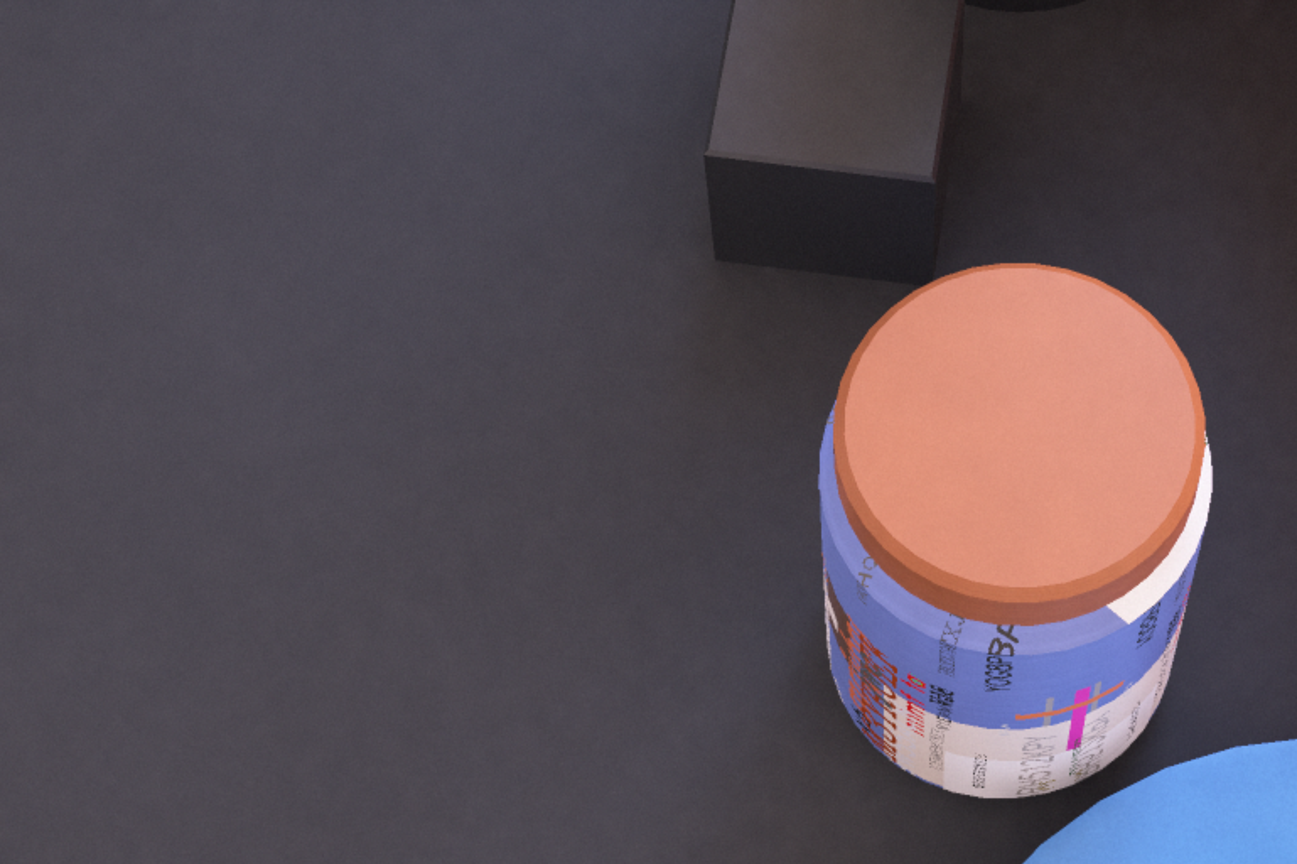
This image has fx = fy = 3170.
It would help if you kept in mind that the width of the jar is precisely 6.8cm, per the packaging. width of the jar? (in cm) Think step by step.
Real size = 6.8 cm, as given
So the width is 6.8 cm.
